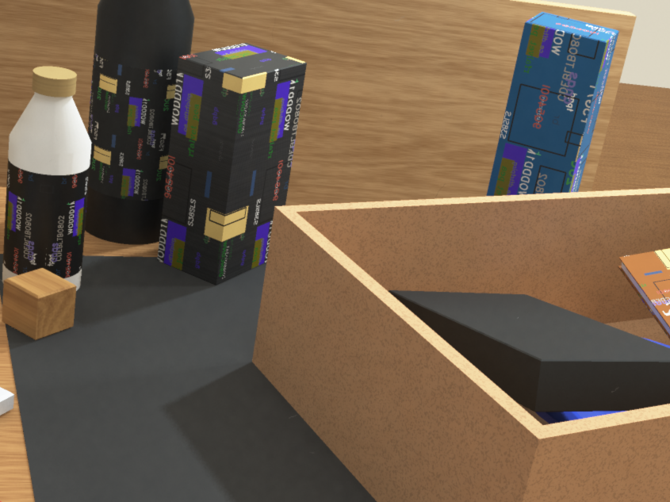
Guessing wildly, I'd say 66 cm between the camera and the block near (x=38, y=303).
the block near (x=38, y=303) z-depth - 86 cm
